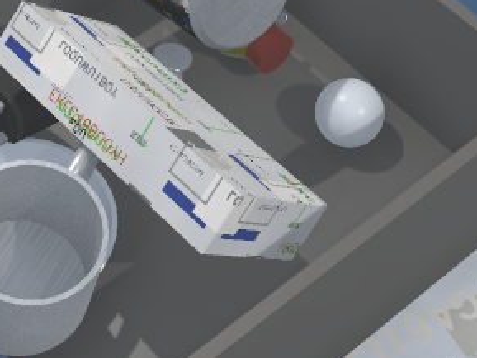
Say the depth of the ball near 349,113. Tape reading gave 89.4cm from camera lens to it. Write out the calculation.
Distance from the camera ≈ 89.4 cm (from the question)
No estimate is needed, so the answer is 89.4 cm.
